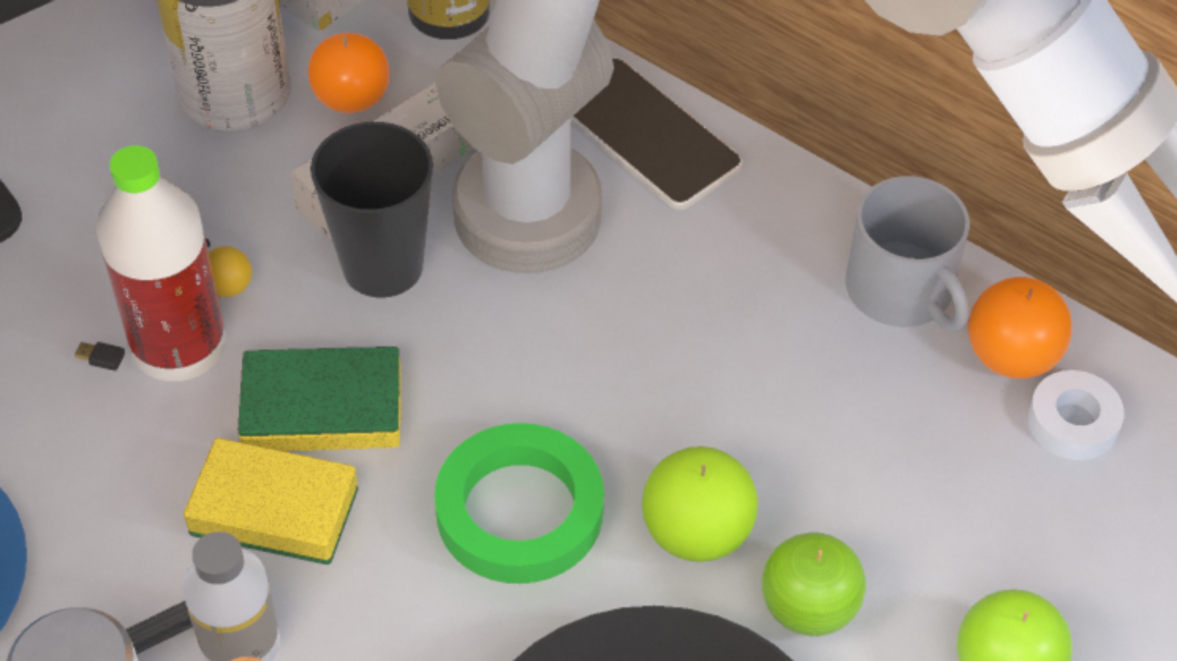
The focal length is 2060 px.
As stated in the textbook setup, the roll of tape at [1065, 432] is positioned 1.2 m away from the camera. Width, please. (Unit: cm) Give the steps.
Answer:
Distance from the camera = 120.0 cm (your figure)
Edges: (1031, 400), (1118, 429)
Size in pixels = √((1118 - 1031)² + (429 - 400)²) = 92 px
Physical size = distance from the camera × size in pixels / focal length = 120.0 × 92 / 2060 = 5.4 cm
